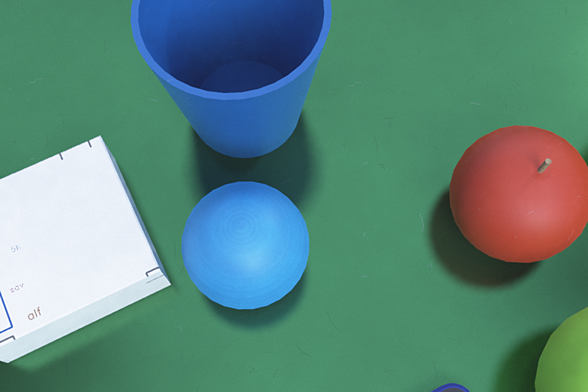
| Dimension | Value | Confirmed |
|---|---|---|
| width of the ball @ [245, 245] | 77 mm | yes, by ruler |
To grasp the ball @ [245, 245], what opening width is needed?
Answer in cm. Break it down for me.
Actual span ≈ 7.7 cm (from the question)
So the width is 7.7 cm.
